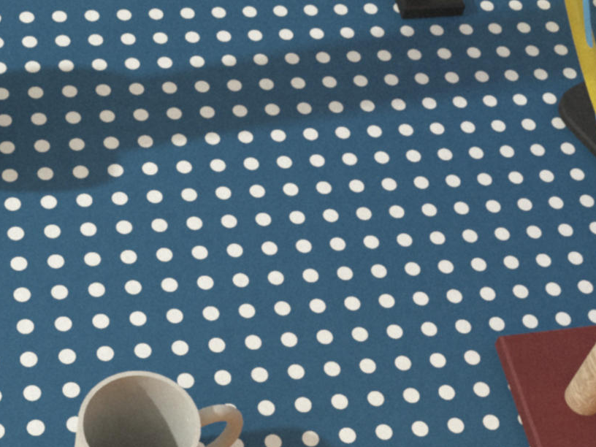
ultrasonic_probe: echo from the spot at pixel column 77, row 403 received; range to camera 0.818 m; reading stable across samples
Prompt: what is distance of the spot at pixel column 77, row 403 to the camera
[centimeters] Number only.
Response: 81.8

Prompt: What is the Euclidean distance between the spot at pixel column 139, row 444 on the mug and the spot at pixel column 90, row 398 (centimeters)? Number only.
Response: 8

